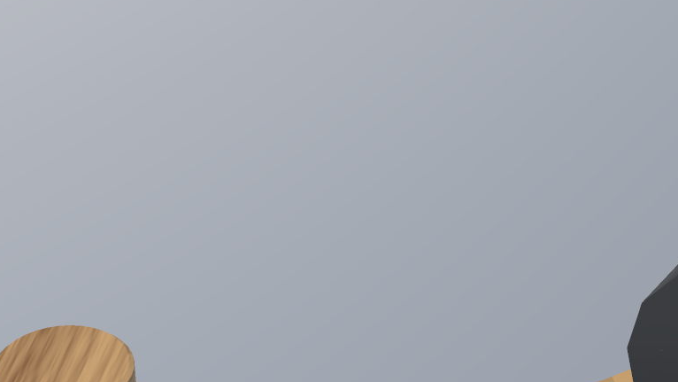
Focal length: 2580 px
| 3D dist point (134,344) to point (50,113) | 139 millimeters |
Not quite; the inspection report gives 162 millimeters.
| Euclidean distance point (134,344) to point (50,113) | 162 millimeters |
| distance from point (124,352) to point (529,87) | 362 millimeters |
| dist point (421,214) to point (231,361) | 138 millimeters |
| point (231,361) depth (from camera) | 1460 millimeters |
